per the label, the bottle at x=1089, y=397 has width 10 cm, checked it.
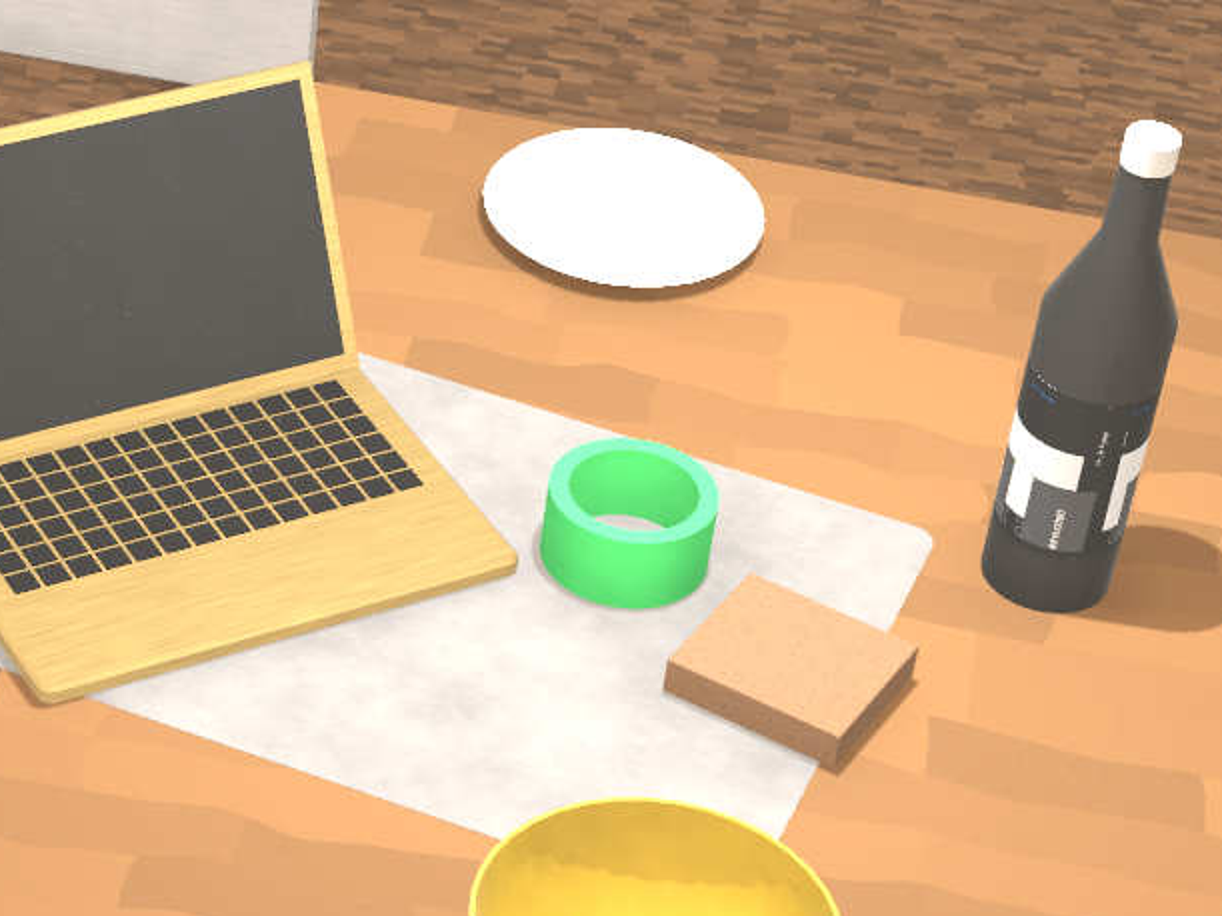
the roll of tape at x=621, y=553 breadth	13 cm
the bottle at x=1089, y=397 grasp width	10 cm
